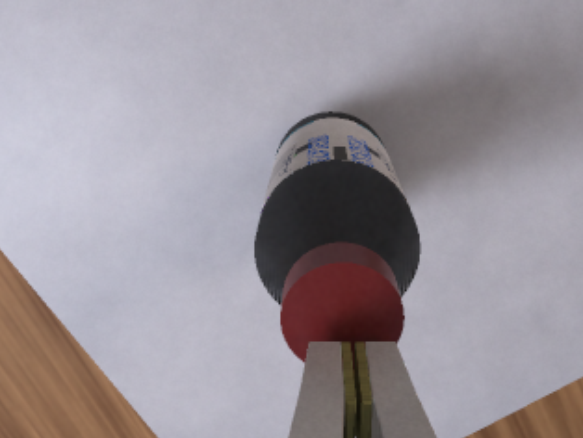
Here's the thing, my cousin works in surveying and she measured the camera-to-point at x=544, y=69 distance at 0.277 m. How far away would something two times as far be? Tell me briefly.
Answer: That comes to 0.554 m.
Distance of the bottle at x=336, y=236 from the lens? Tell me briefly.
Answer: 0.173 m from the camera.
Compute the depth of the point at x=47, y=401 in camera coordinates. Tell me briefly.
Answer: It's 0.341 m away.
